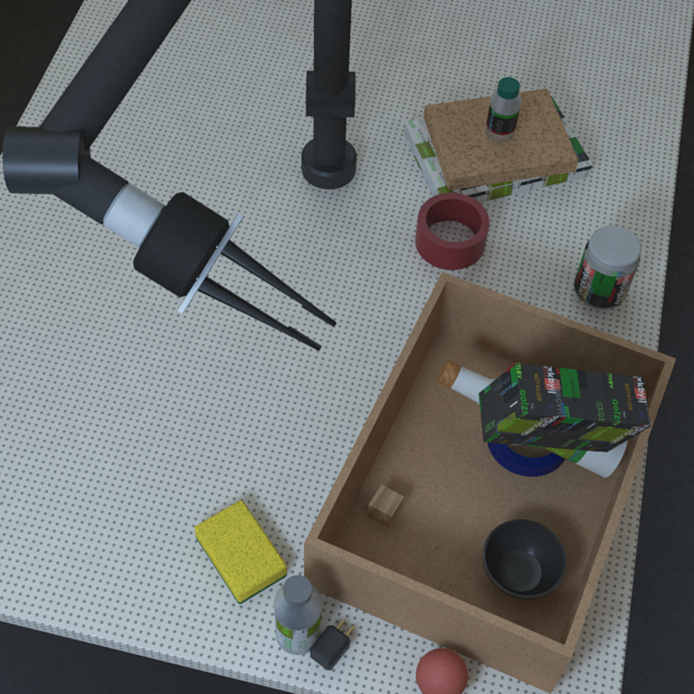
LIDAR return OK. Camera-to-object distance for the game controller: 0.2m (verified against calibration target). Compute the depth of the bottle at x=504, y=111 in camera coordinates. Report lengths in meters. 1.62
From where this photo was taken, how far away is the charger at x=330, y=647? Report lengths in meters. 1.28
